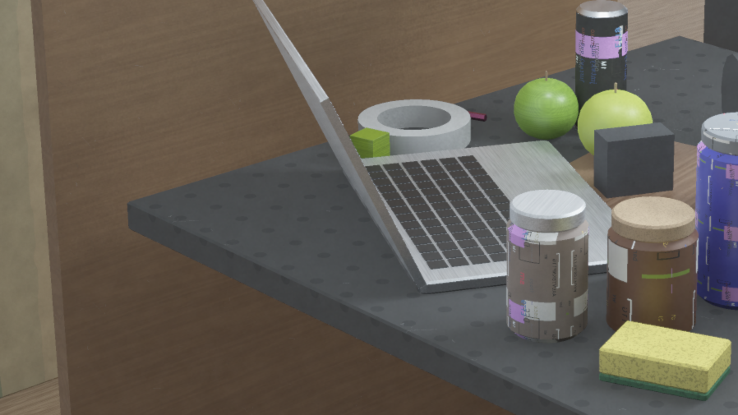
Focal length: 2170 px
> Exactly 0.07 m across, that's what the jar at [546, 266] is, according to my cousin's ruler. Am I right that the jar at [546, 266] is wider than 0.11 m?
nope
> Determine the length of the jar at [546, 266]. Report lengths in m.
0.13
